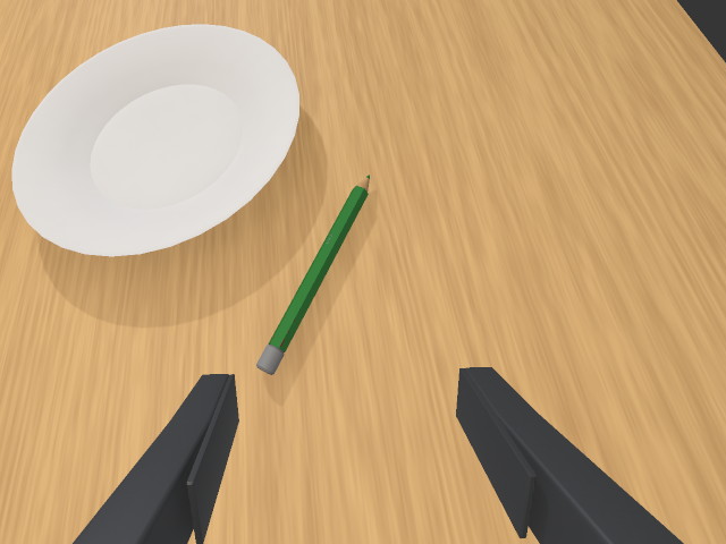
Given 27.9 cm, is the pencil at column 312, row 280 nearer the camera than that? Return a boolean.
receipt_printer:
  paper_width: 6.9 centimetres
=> true
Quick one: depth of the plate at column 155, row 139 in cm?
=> about 24 cm
